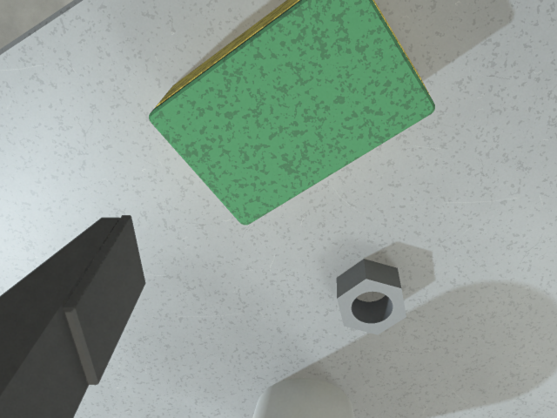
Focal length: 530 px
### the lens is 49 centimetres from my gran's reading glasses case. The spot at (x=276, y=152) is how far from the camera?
Its depth is about 20.3 centimetres.

